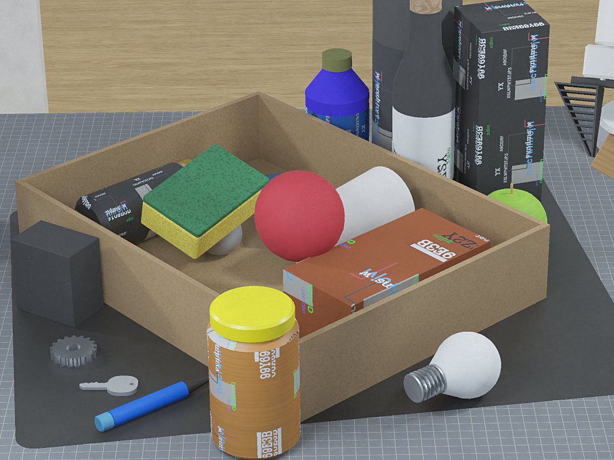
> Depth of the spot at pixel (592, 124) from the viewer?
2.09m
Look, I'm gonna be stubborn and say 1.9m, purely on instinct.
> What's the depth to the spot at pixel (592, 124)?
2.09m
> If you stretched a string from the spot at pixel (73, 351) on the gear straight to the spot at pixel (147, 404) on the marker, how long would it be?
0.11m
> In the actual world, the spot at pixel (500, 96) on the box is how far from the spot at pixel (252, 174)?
0.25m
